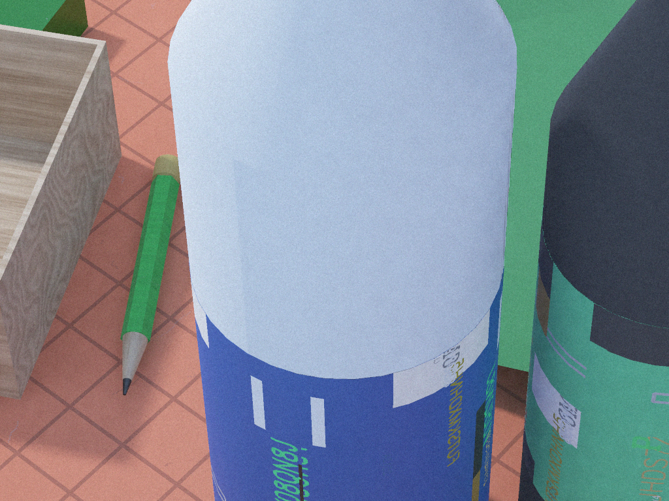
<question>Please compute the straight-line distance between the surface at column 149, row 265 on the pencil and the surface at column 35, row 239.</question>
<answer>2.2 in</answer>
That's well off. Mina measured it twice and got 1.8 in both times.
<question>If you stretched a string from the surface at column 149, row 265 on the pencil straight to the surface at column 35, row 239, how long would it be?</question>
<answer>1.8 in</answer>
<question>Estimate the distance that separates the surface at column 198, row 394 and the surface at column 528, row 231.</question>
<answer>4.6 in</answer>
